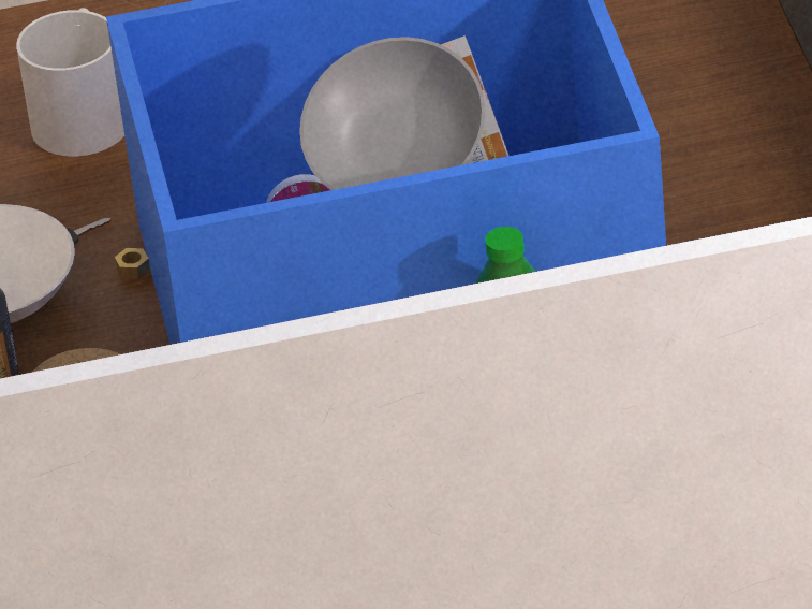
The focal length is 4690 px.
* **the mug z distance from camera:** 4.06 meters.
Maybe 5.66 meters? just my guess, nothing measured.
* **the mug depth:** 4.06 meters.
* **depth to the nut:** 3.99 meters.
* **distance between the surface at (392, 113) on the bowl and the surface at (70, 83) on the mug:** 0.37 meters.
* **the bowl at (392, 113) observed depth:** 3.83 meters.
